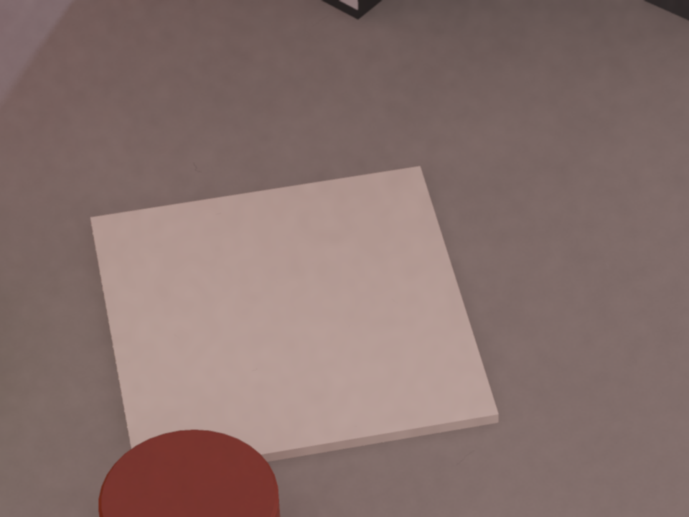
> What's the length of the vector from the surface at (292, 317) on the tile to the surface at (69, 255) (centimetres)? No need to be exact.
8 cm
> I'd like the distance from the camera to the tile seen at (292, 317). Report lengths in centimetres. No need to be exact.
74 cm
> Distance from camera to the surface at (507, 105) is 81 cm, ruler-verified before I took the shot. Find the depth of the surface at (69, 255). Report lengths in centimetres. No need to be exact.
77 cm
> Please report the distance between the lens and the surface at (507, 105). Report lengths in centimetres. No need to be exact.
81 cm
